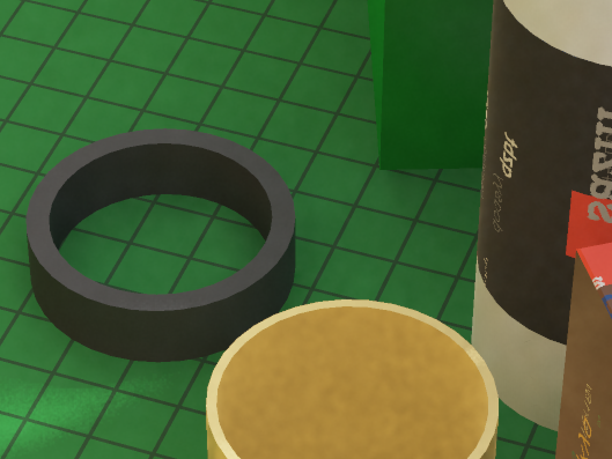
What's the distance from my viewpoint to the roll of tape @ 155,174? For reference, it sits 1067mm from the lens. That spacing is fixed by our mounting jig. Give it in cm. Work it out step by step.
Depth = 106.7 cm (your figure)
No estimate is needed, so the answer is 106.7 cm.
